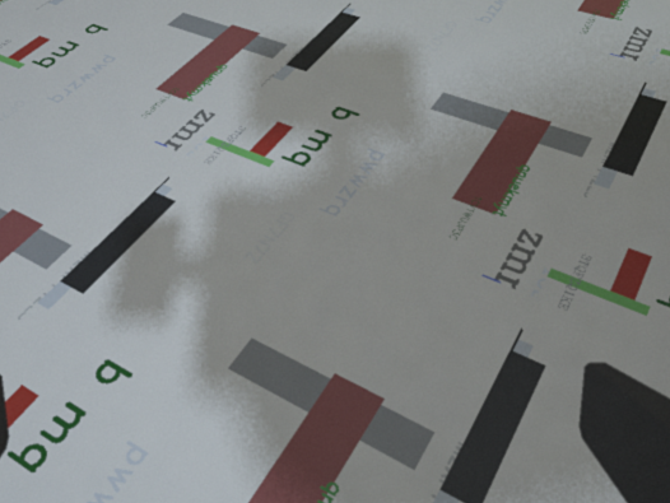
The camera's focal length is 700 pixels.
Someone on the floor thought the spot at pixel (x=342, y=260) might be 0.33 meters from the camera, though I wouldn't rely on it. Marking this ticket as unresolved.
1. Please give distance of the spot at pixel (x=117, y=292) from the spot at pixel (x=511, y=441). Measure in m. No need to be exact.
0.15 meters
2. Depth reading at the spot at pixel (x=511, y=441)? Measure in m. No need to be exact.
0.22 meters
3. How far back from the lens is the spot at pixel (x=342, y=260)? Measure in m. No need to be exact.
0.27 meters
